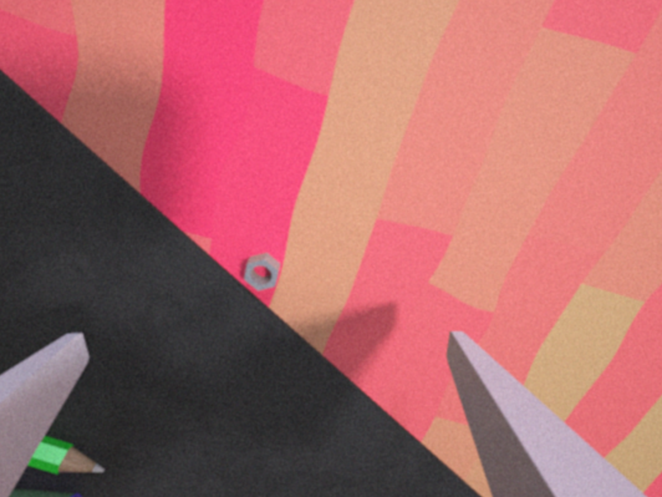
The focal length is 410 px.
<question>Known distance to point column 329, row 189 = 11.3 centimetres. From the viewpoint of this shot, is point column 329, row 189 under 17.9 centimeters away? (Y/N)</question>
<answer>Y</answer>
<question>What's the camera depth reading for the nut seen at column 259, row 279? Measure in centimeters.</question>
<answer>about 12.3 centimeters</answer>
